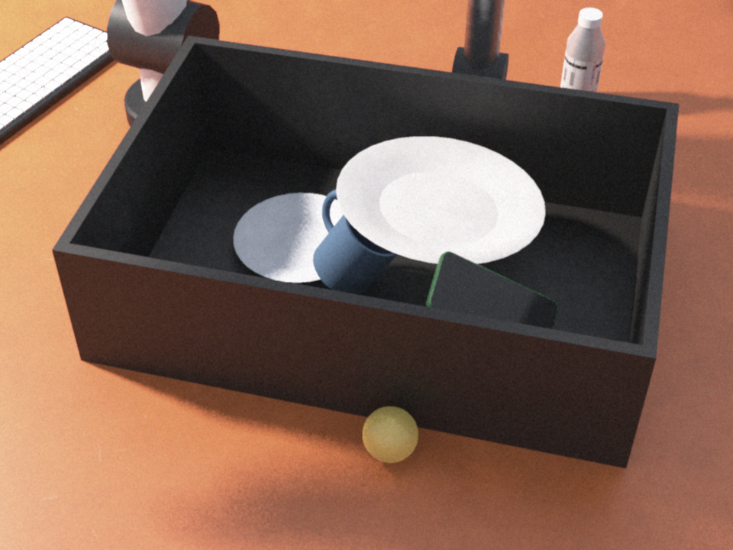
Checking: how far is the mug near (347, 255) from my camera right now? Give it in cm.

127.5 cm.

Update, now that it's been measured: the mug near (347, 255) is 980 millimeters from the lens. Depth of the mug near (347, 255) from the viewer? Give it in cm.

98 cm.

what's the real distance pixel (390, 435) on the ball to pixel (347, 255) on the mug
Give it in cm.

17.6 cm.

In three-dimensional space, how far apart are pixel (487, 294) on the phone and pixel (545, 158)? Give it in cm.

21.6 cm.

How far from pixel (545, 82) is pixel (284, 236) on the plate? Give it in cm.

37.4 cm.

